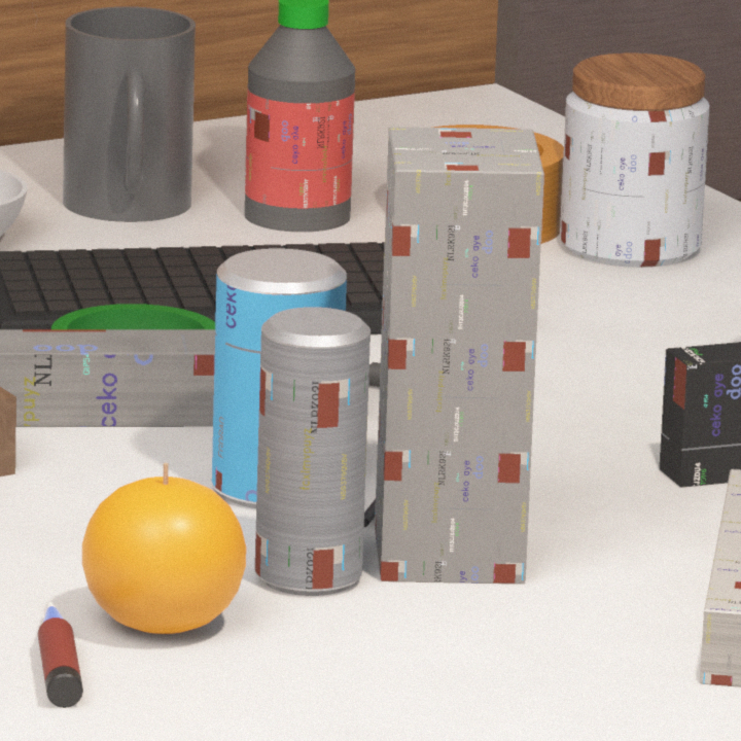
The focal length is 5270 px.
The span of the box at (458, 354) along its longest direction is 0.22 m.
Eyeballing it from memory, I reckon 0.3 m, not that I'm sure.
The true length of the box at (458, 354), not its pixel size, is 0.22 m.
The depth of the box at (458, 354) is 2.56 m.
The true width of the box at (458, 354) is 0.08 m.
